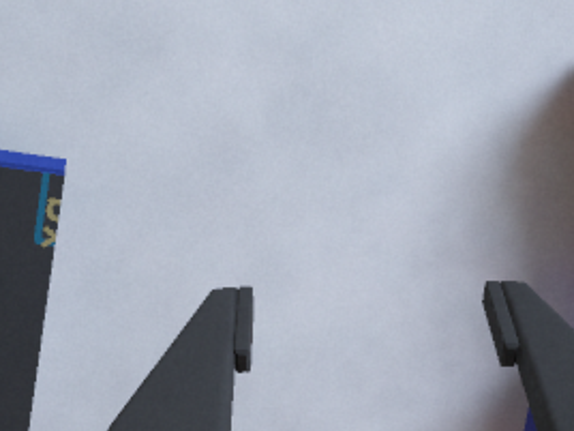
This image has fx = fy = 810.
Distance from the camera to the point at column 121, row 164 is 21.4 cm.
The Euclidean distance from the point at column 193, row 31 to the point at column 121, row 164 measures 4 cm.
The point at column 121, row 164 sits 21.4 cm from the camera.
